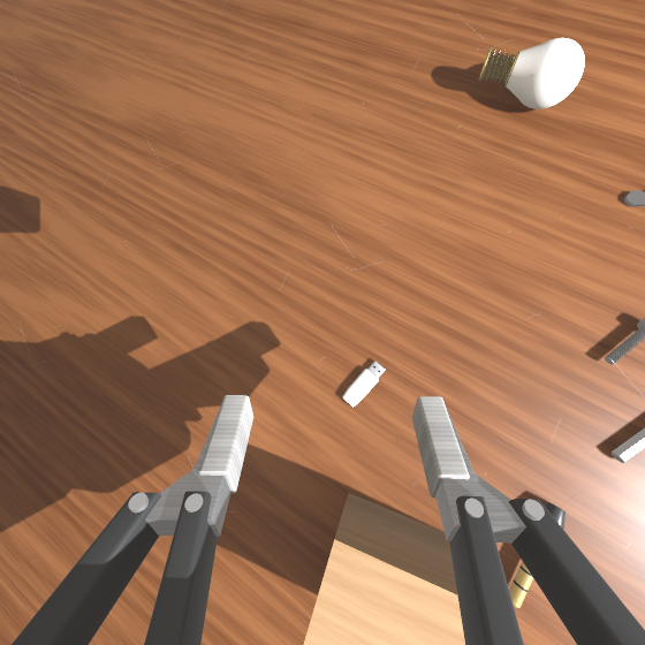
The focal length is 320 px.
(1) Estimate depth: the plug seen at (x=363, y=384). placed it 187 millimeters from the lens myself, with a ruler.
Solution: 187 millimeters
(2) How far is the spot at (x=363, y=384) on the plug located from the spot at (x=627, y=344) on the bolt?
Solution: 137 millimeters
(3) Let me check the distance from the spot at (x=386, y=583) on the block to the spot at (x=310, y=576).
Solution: 77 millimeters
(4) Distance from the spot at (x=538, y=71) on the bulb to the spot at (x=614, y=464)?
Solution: 215 millimeters
